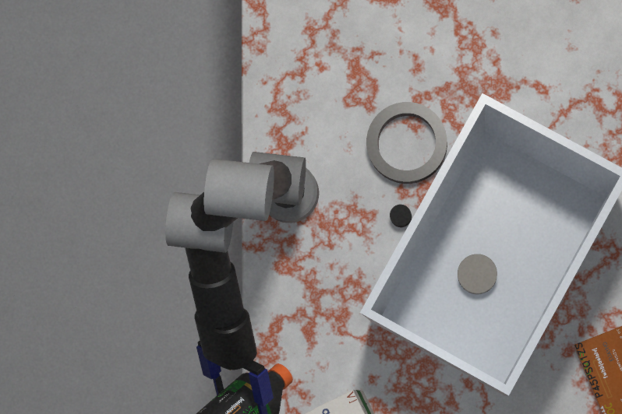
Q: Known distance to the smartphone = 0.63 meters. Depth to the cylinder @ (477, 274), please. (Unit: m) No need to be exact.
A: 2.3 meters
